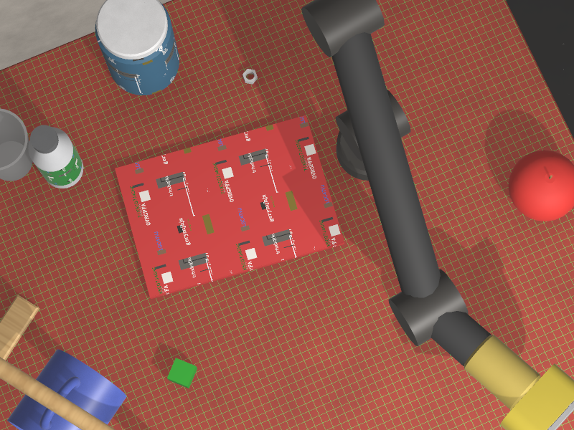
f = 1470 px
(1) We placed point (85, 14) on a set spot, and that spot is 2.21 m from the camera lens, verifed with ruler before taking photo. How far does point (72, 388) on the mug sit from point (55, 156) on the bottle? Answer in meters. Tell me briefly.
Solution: Straight line: 0.31 m.
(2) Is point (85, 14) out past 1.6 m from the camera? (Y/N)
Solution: Y
